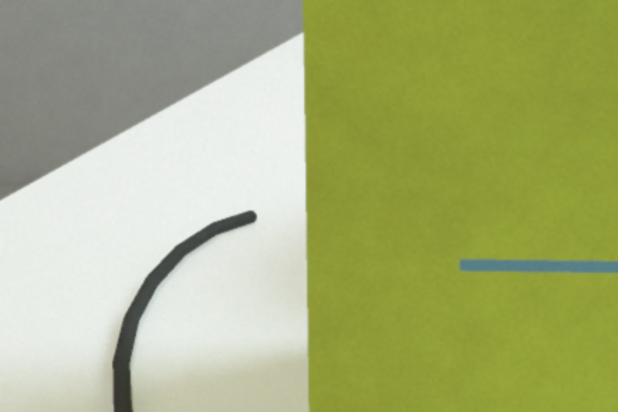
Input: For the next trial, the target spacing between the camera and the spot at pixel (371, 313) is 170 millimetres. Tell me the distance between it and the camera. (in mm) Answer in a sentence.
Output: The z-distance from the camera to the spot at pixel (371, 313) is 250 millimetres.
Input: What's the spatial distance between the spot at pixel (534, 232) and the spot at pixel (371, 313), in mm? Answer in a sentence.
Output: Measured point to point, the spot at pixel (534, 232) and the spot at pixel (371, 313) are 25 millimetres apart.
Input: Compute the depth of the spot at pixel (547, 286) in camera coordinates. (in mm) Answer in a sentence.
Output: The distance between the lens and the spot at pixel (547, 286) is 246 millimetres.
